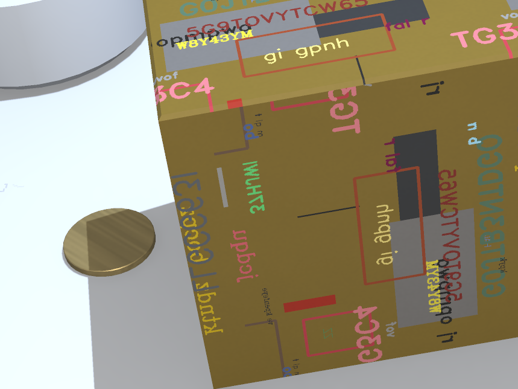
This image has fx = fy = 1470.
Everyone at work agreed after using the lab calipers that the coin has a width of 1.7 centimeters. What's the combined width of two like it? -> 3.4 centimeters
